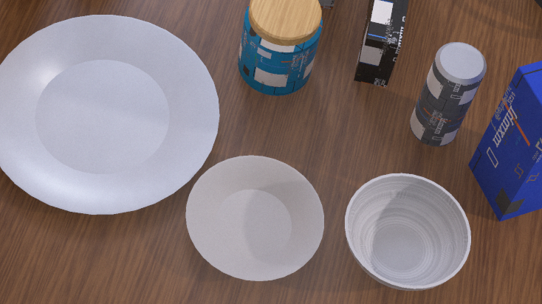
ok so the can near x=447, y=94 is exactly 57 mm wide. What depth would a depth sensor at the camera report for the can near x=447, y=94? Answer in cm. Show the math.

True span ~ 5.7 cm (given)
Edge pixels: (424, 83), (470, 105)
Span in the image = sqrt((470 - 424)**2 + (105 - 83)**2) = 51 px
Focal length ~ 1140 px
Distance = focal length * true span / span in the image = 1140 * 5.7 / 51 = 127.4 cm
